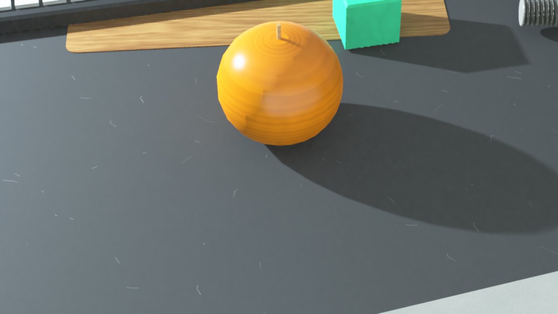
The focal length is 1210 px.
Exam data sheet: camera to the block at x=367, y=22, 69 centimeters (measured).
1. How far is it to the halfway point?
That would be 34.5 centimeters.
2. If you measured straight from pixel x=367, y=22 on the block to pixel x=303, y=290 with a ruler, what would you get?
It comes to 18.4 centimeters.
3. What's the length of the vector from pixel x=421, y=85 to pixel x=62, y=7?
Straight line: 21.8 centimeters.
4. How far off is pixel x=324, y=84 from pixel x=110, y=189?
Straight line: 12.4 centimeters.
